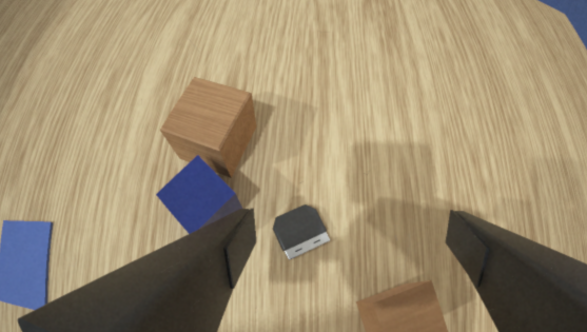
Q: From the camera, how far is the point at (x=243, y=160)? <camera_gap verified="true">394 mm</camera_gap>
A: 394 mm
